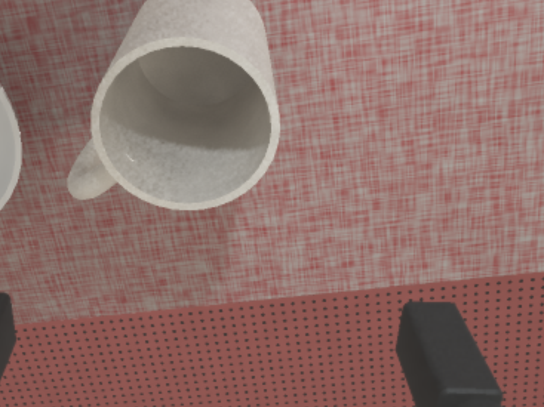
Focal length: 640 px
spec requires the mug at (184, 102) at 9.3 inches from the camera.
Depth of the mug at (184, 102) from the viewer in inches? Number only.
12.3
